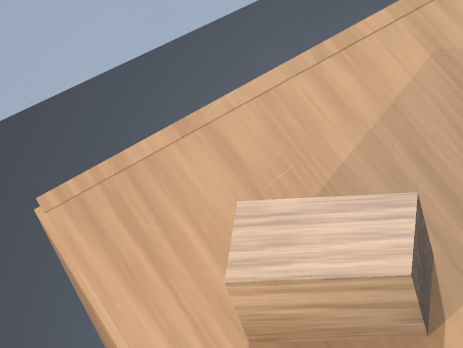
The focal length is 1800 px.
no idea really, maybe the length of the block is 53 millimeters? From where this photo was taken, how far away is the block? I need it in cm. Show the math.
True size: about 8.8 cm
Edges: (226, 271), (432, 264)
Apparent size = sqrt((432 - 226)^2 + (271 - 264)^2) = 206 px
Depth = focal length * true size / apparent size = 1800 * 8.8 / 206 = 76.9 cm
